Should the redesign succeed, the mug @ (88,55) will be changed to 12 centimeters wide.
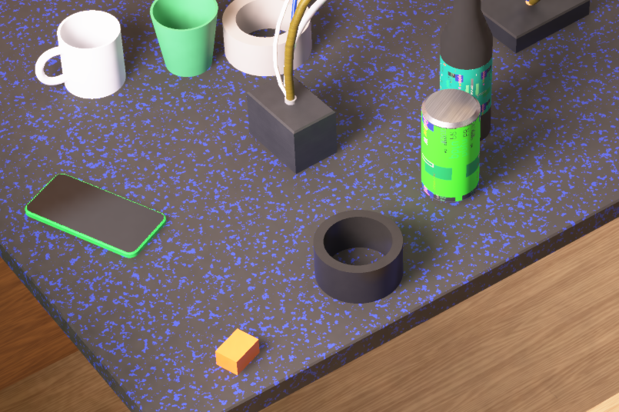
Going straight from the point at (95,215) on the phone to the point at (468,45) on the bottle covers 47 centimeters.
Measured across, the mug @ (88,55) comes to 10 centimeters.
